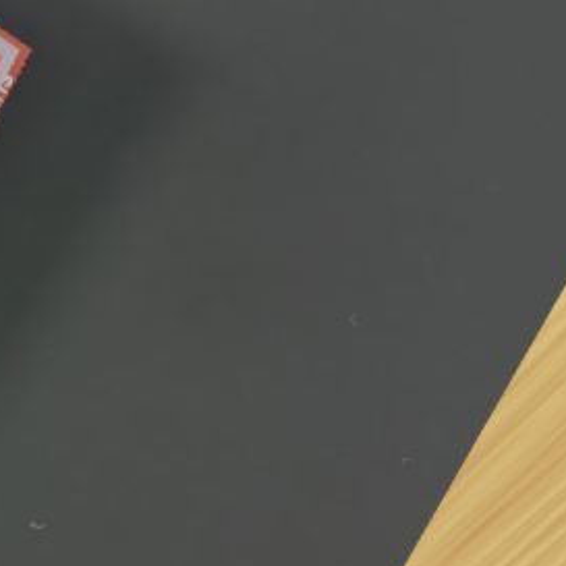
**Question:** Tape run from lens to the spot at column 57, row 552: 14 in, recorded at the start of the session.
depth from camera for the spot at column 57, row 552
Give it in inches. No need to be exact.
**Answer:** 14

